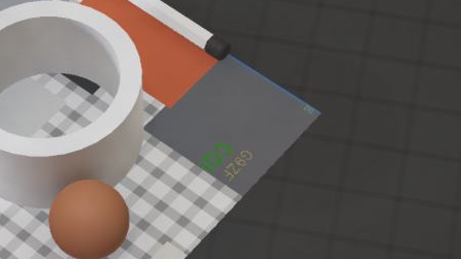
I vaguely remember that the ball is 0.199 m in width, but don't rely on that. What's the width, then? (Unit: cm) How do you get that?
Distance from the camera ≈ 73.5 cm
Opposite edges: (60, 191), (117, 248)
Span in the image = √((117 − 60)² + (248 − 191)²) = 81 px
Focal length ≈ 1520 px
True span = distance from the camera × span in the image ÷ focal length = 73.5 × 81 ÷ 1520 = 3.9 cm
